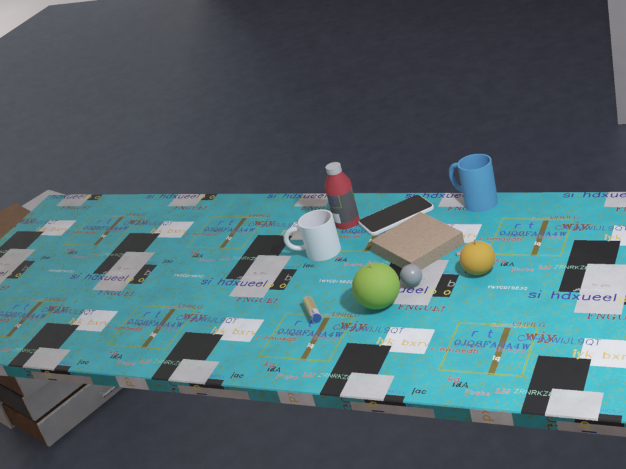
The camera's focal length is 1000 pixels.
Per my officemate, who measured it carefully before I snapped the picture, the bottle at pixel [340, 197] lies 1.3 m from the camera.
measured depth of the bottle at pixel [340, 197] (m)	1.3
